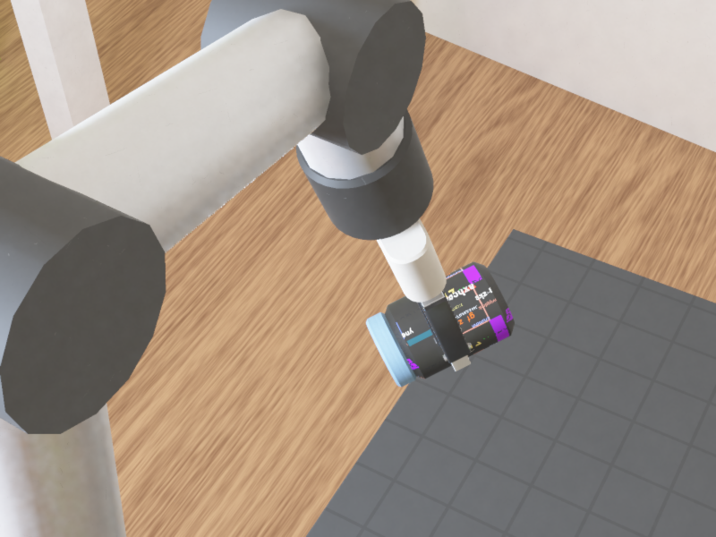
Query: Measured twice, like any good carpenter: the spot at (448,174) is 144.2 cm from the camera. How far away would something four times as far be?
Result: 576.8 cm
